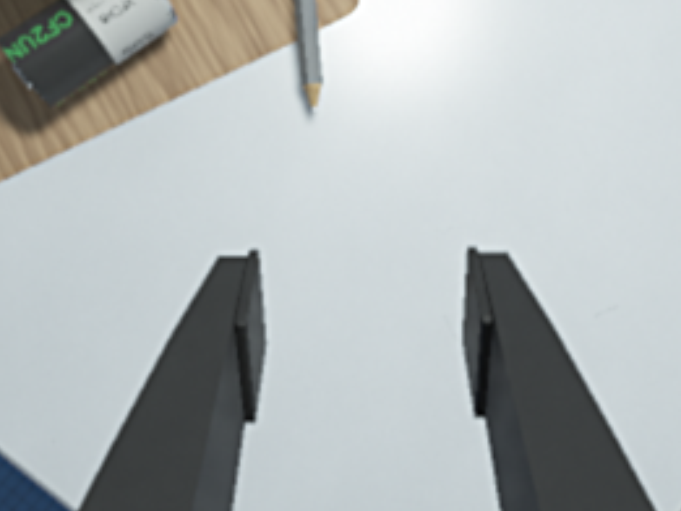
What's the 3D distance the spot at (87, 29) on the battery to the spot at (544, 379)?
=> It comes to 0.28 m.
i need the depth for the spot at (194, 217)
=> I'd say 0.365 m.
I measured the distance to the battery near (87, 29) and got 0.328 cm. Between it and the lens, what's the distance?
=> That 0.328 cm doesn't fit this picture. I'd estimate 0.328 m.
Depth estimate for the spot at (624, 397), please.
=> 0.389 m.
